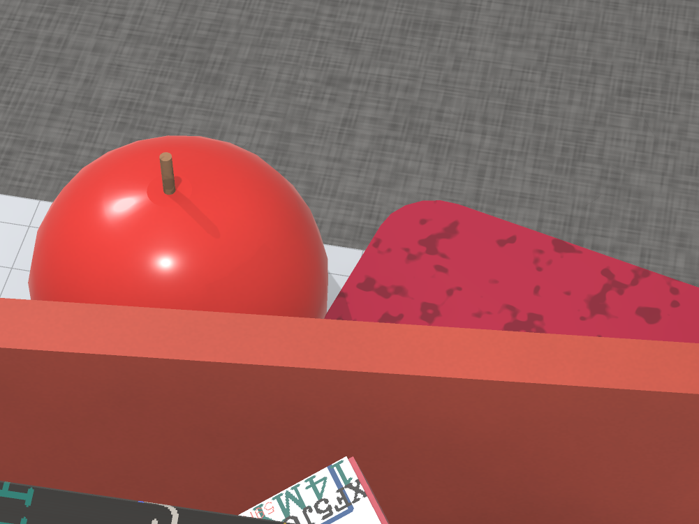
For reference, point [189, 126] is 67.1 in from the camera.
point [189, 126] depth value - 67.1 in.
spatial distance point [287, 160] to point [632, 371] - 52.9 in.
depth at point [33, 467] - 14.8 in.
